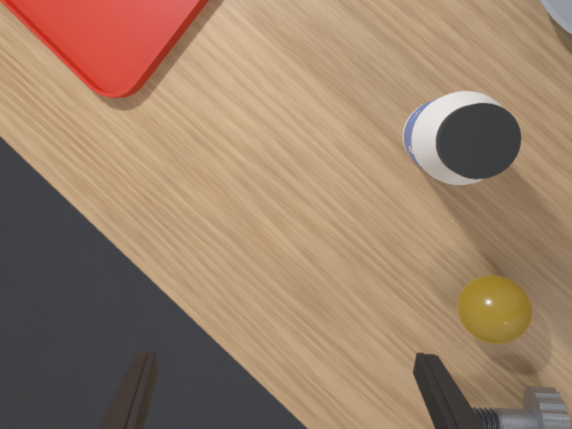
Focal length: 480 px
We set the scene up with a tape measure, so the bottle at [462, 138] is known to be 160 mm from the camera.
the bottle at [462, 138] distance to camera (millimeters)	160
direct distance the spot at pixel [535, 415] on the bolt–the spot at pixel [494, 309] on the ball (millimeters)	66
